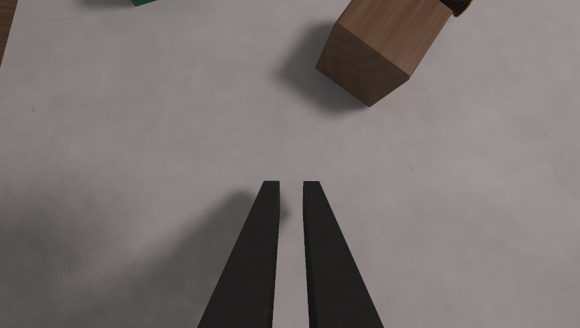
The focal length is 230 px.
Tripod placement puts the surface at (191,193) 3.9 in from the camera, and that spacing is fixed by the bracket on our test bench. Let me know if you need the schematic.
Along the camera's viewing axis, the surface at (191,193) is 3.9 in out.
